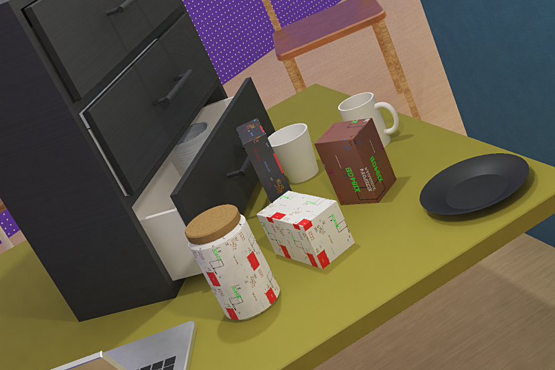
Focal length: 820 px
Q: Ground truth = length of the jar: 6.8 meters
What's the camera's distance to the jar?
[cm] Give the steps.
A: 6.8 meters can't be right, so I'll go by the picture.
Physical span ≈ 16.6 cm
Endpoints: (206, 210), (258, 315)
Apparent span = √((258 − 206)² + (315 − 210)²) = 117 px
Depth = focal length × physical span ÷ apparent span = 820 × 16.6 ÷ 117 = 116.3 cm
